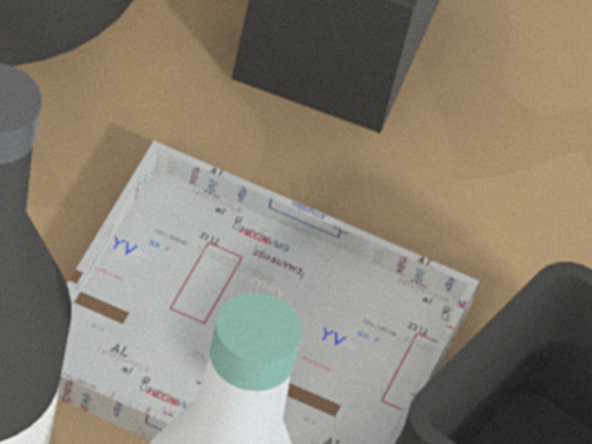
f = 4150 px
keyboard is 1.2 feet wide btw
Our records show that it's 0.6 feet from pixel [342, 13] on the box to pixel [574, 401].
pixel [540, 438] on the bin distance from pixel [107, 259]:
0.6 feet.
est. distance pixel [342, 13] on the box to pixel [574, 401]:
0.6 feet.
